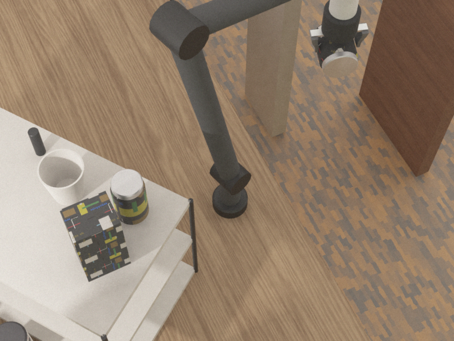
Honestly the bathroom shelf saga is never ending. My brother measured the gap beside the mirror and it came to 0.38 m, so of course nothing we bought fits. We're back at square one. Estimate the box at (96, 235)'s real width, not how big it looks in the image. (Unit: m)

0.08

